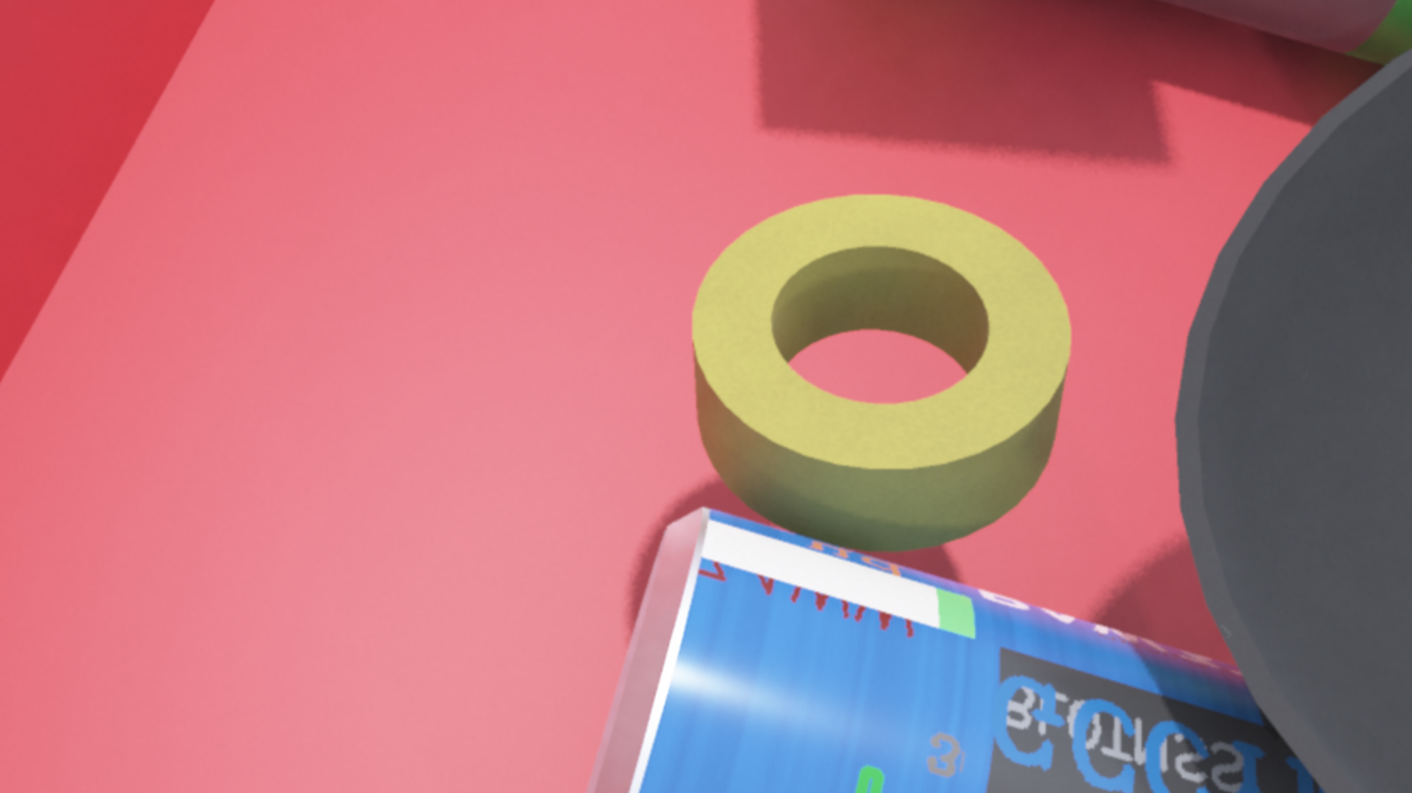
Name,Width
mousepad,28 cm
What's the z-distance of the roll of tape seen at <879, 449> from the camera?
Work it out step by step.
Physical size ≈ 5.3 cm
Edge pixels: (695, 372), (1066, 372)
Apparent size = 1066 - 695 = 371 px
Focal length ≈ 1750 px
Depth = focal length · physical size / apparent size = 1750 · 5.3 / 371 = 25.0 cm
